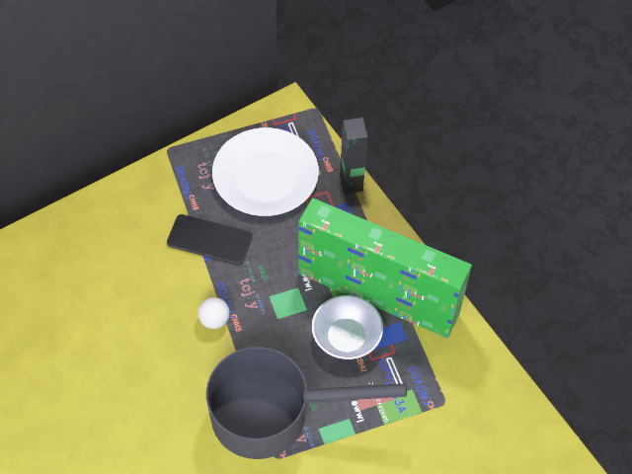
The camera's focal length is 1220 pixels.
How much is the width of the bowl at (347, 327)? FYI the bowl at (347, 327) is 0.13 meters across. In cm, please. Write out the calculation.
Actual size = 13.0 cm (as stated)
No estimate is needed, so the answer is 13.0 cm.
